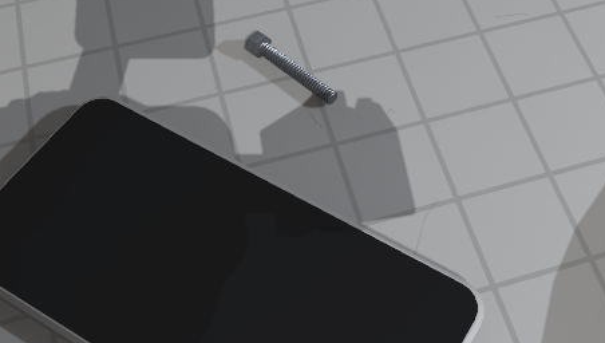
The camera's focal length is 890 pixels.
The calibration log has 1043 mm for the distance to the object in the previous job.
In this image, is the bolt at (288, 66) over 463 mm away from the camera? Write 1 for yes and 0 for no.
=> 0
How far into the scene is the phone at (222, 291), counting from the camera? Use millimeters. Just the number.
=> 258
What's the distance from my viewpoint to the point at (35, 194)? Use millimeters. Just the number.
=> 280
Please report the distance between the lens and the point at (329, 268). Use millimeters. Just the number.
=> 259
